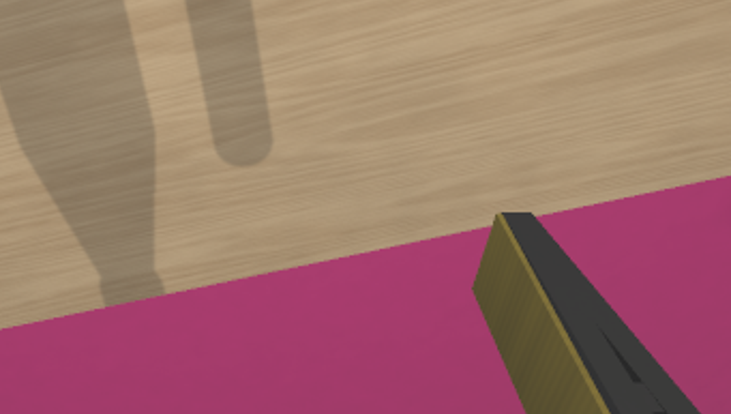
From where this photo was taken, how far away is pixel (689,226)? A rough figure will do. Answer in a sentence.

The depth is 189 centimetres.

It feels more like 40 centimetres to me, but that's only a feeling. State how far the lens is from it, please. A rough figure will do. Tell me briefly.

Roughly 189 centimetres.

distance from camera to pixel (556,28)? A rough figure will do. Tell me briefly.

About 32 centimetres.

